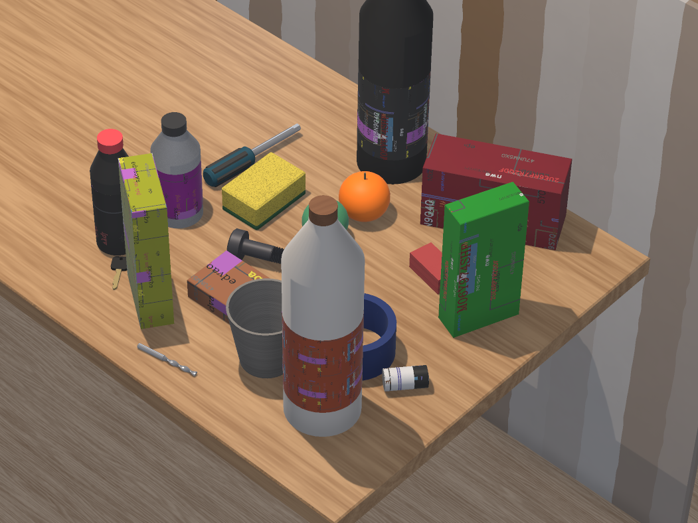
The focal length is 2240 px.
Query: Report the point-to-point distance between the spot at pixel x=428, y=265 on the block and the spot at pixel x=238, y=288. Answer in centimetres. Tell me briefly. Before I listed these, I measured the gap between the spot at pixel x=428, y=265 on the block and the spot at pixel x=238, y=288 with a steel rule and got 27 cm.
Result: From what you told me, 27 cm.
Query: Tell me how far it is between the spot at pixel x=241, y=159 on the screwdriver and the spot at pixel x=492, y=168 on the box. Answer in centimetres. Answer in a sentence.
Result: I get 35 cm.
